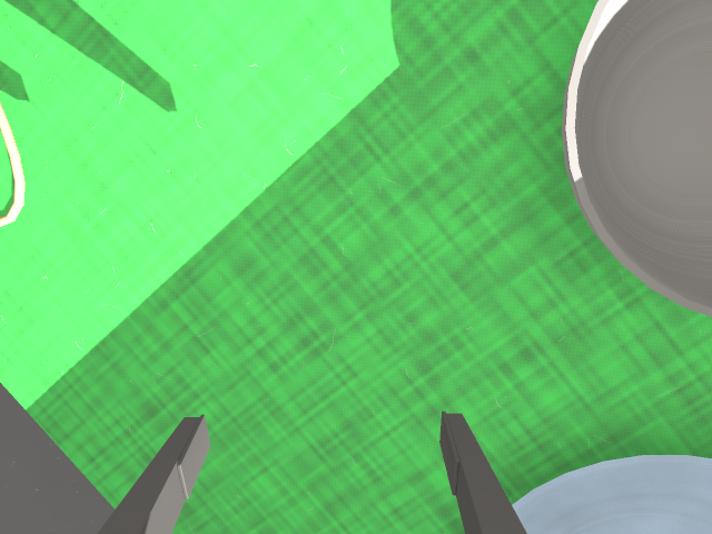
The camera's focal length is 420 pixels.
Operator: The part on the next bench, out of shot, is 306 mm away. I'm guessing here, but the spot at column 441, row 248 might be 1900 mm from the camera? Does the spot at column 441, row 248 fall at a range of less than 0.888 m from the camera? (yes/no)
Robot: yes
